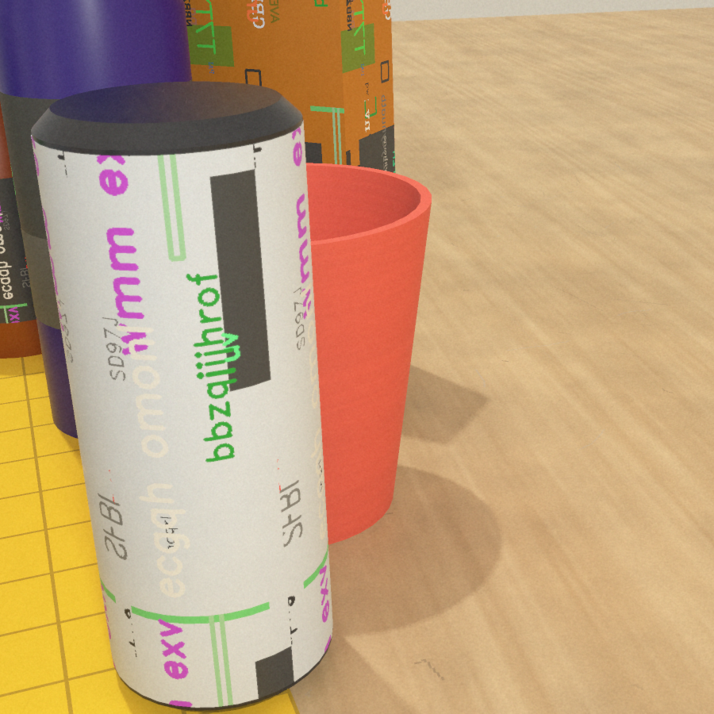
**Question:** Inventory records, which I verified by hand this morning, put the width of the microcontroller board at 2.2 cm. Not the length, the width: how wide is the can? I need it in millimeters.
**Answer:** 51 mm

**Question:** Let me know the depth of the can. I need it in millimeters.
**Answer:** 218 mm

